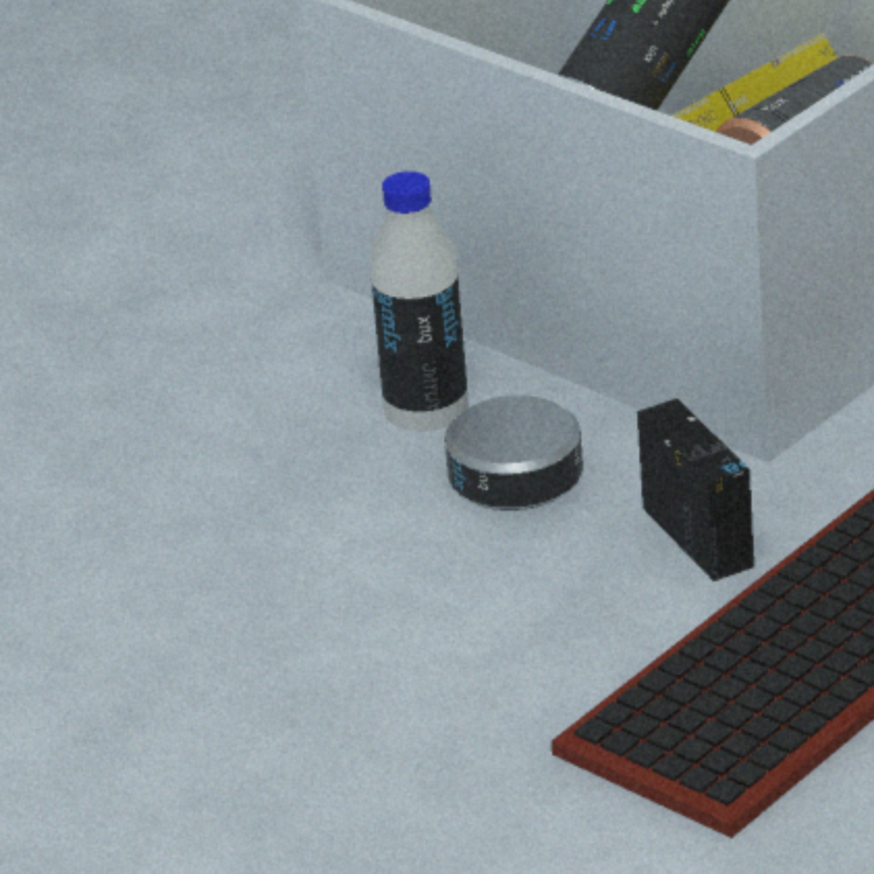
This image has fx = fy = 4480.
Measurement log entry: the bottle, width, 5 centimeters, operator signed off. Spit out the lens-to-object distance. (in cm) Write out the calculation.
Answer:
Real size ≈ 5.0 cm (your figure)
Endpoints: (375, 304), (460, 297)
Size in pixels = √((460 − 375)² + (304 − 297)²) = 85 px
Depth = focal length × real size ÷ size in pixels = 4480 × 5.0 ÷ 85 = 263.5 cm
